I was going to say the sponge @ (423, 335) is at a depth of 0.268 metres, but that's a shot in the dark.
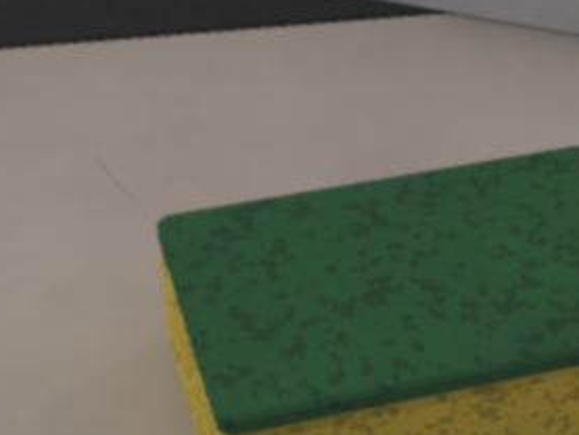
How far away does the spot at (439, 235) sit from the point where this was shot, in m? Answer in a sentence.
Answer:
It's about 0.353 metres away.
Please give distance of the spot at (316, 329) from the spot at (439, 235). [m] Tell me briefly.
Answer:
~0.045 metres
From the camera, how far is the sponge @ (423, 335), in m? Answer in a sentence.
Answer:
I'd estimate 0.325 metres.
